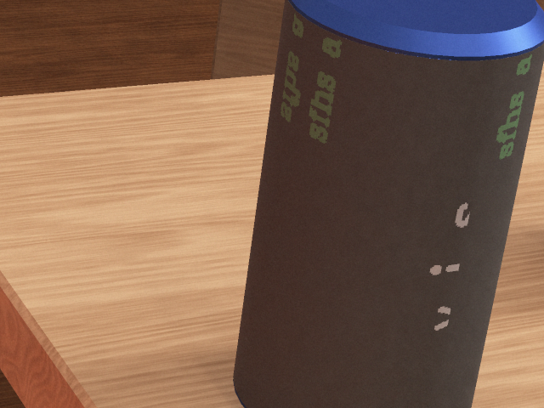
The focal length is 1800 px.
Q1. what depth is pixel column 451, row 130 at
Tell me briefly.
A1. Estimated at 42.6 cm.

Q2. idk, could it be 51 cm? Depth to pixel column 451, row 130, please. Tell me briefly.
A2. Depth: 42.6 cm.

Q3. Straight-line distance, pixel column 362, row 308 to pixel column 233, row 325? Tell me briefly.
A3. ~8.8 cm

